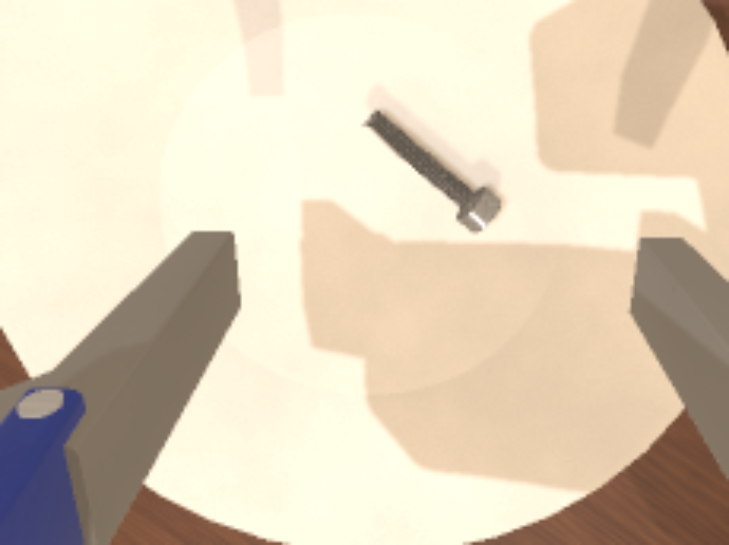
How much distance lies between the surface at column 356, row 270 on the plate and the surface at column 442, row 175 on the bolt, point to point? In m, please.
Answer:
0.039 meters.
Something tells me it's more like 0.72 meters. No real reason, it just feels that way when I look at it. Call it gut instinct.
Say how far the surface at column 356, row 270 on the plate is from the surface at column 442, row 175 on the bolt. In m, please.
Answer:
0.039 meters.
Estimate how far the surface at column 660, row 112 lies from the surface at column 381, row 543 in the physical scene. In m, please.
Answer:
0.142 meters.
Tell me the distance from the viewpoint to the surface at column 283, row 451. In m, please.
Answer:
0.199 meters.
